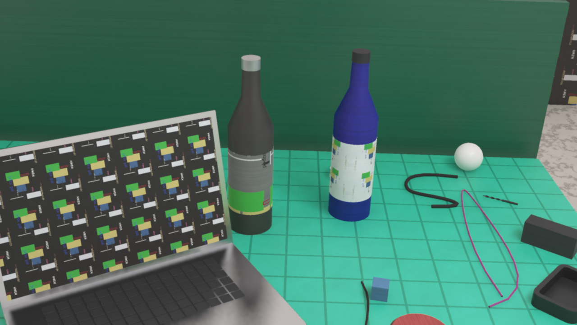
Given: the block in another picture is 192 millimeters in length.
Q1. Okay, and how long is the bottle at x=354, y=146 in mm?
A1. 307 millimeters

